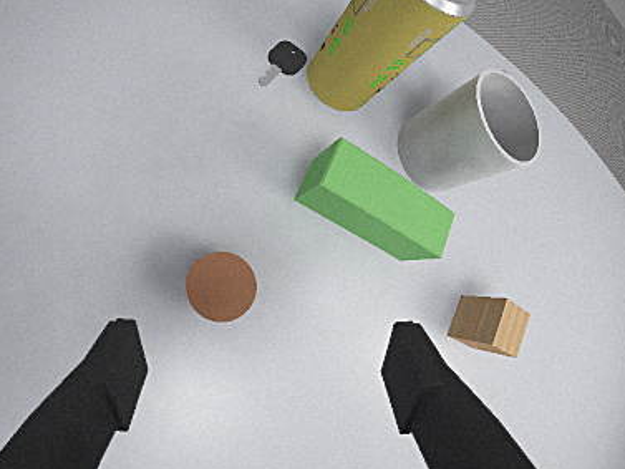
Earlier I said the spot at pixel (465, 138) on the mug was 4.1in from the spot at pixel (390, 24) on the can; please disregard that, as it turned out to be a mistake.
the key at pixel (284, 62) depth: 9.8in
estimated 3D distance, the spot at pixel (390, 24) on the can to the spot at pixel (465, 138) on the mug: 3.4in
